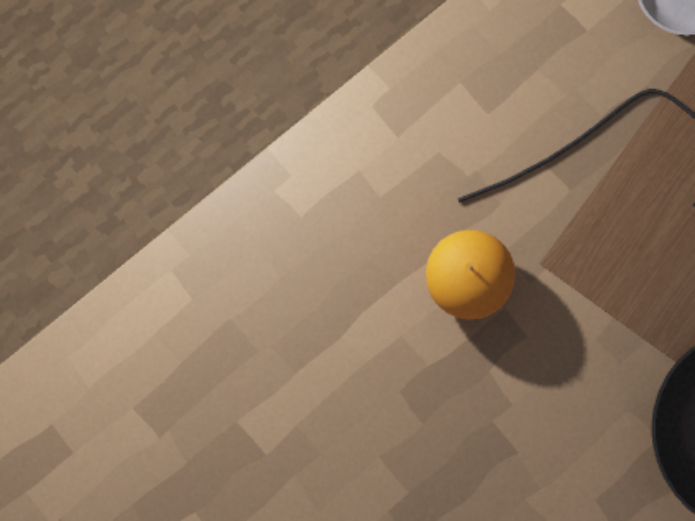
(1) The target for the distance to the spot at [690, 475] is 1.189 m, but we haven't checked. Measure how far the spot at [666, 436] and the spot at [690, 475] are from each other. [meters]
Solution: 0.042 m
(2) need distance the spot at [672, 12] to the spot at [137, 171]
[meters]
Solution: 1.218 m
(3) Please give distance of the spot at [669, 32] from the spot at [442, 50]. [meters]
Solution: 0.212 m
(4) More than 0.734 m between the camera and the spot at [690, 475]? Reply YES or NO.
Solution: YES
